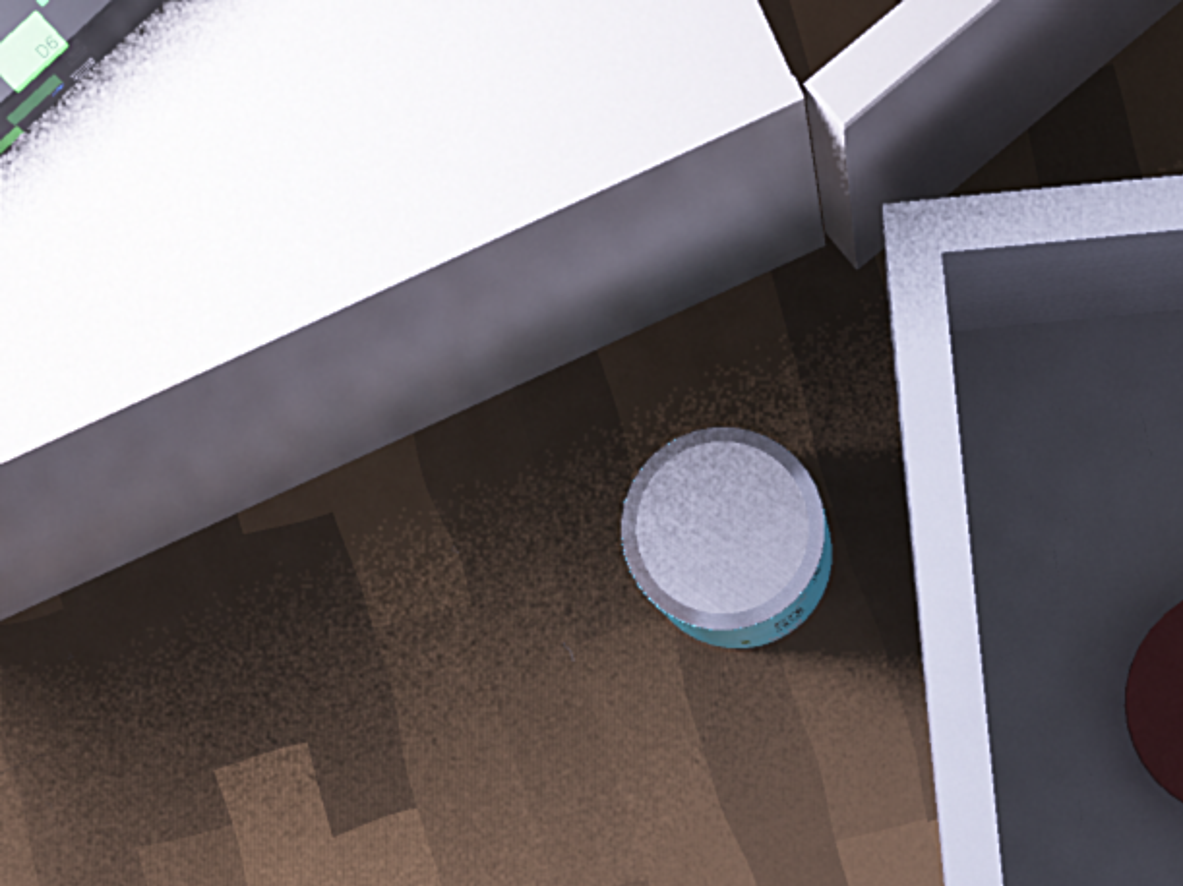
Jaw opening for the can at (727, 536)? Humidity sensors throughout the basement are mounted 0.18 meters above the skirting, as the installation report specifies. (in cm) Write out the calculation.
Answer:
Depth: about 154.5 cm
Edges: (658, 607), (801, 465)
Size in the image = sqrt((801 - 658)^2 + (607 - 465)^2) = 202 px
Focal length: about 5930 px
True size = depth * size in the image / focal length = 154.5 * 202 / 5930 = 5.3 cm
